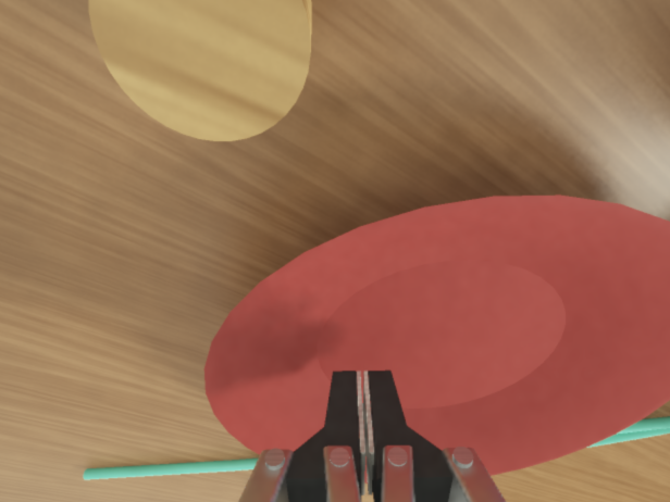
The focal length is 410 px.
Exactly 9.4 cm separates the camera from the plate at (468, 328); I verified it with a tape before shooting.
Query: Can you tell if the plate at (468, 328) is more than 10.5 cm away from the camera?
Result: No.
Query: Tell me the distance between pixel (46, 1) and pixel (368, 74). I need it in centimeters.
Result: Around 4.2 cm.
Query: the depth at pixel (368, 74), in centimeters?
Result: Around 5.9 cm.
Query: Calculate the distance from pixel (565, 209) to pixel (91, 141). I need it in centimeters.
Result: Around 7.1 cm.
